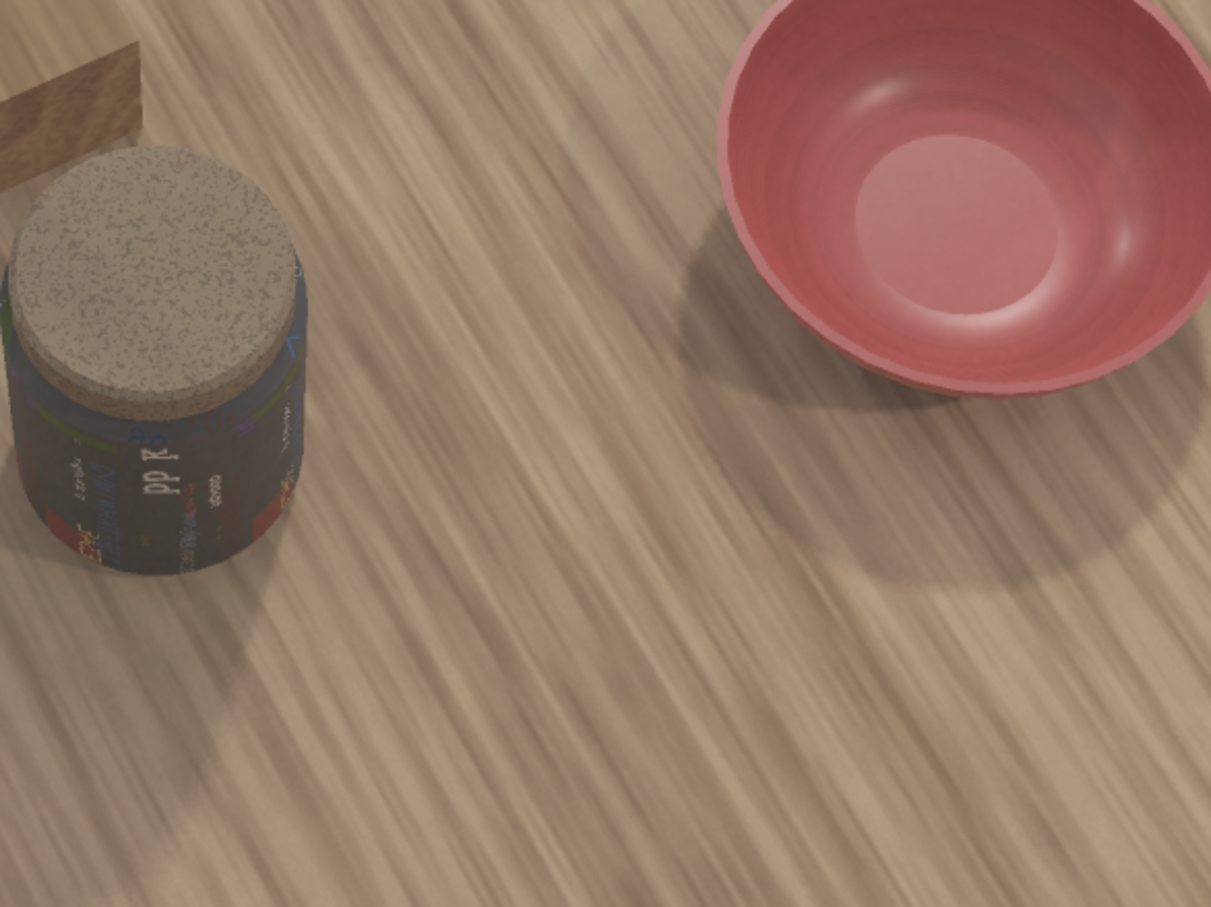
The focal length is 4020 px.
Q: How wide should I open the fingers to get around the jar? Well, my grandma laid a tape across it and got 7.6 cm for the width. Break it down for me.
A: Actual span = 7.6 cm (your figure)
There's nothing to calculate: the width is 7.6 cm.
